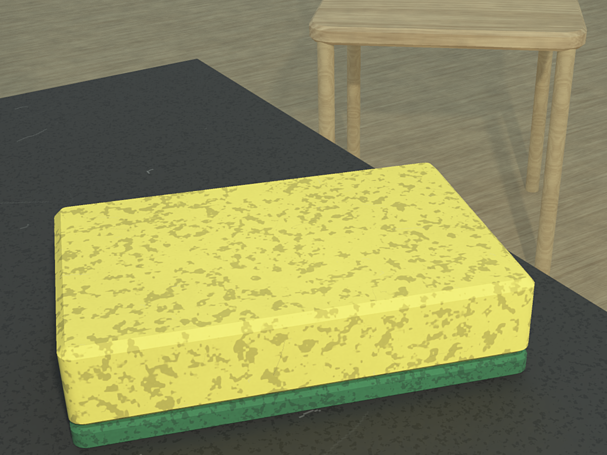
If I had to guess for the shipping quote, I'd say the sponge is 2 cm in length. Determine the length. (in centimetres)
11.1 cm
